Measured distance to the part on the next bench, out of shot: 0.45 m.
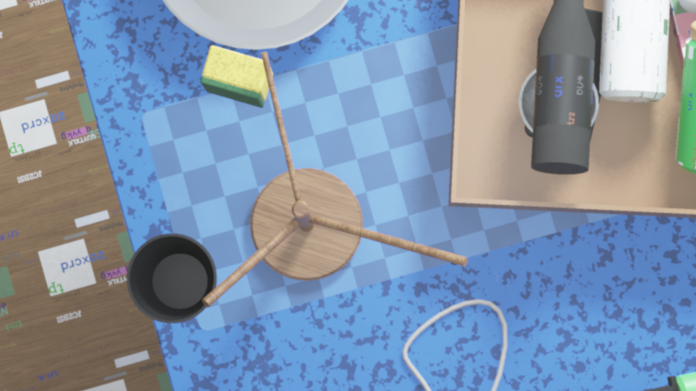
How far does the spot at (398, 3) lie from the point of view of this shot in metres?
2.59 m

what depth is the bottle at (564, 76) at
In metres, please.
2.47 m

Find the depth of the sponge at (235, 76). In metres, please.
2.26 m

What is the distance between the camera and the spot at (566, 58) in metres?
2.47 m

